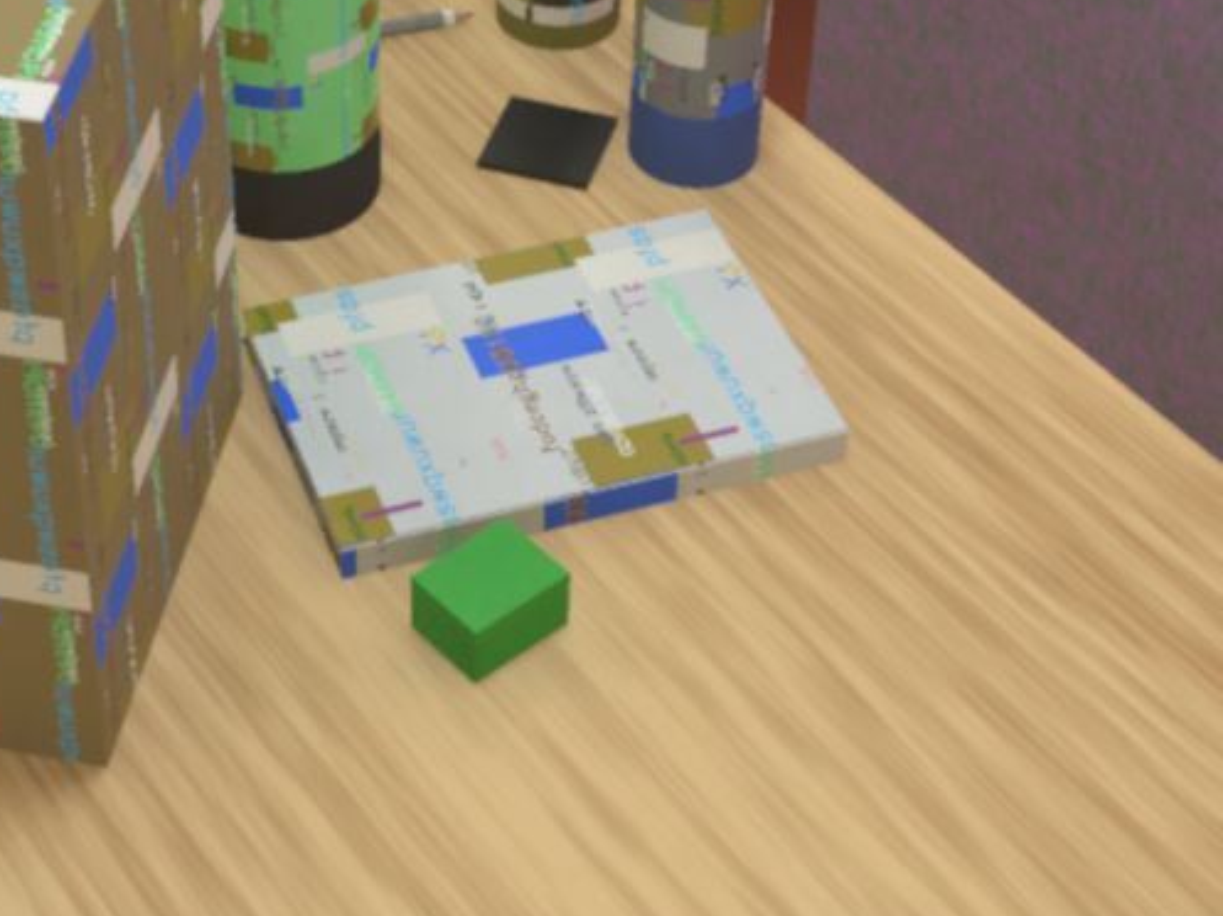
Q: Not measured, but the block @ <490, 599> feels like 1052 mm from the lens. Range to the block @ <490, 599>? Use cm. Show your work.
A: True size ≈ 5.6 cm
Edge pixels: (428, 638), (553, 559)
Size in the image = √((553 - 428)² + (638 - 559)²) = 148 px
Focal length ≈ 2860 px
Distance = focal length × true size / size in the image = 2860 × 5.6 / 148 = 108.2 cm
